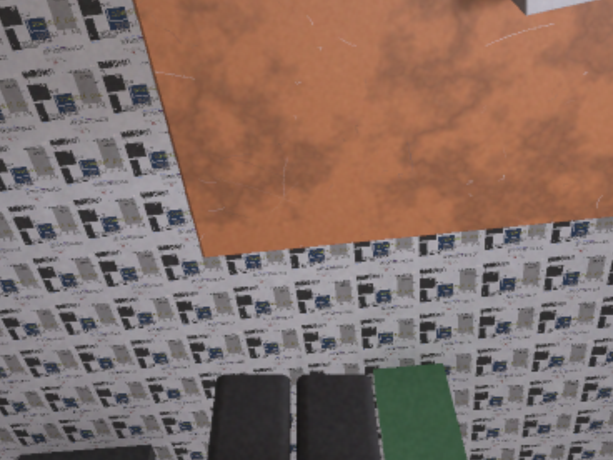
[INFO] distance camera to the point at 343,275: 165 cm.
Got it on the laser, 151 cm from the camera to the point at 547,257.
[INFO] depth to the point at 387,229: 37 cm.
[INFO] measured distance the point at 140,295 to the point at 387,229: 129 cm.
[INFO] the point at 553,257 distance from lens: 151 cm.
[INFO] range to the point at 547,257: 151 cm.
